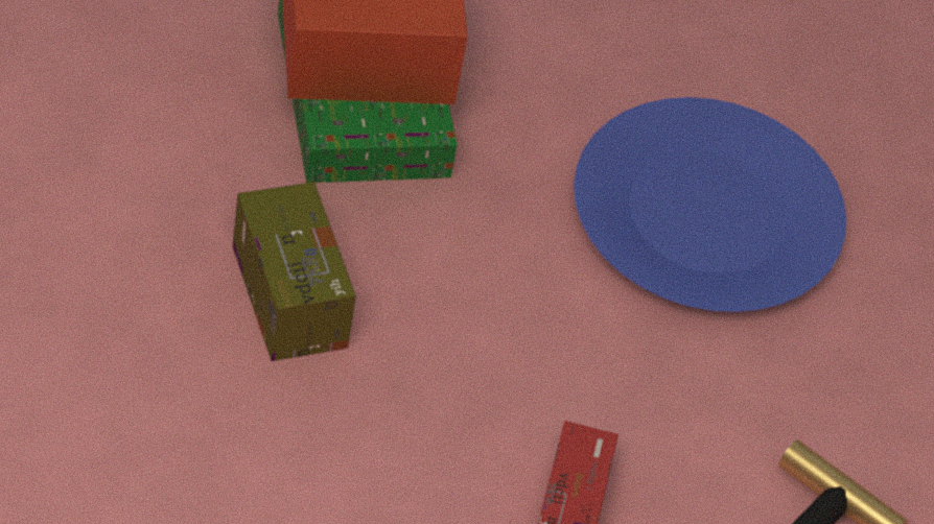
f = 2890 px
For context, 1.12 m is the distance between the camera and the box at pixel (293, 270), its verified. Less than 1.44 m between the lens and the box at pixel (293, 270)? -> Yes
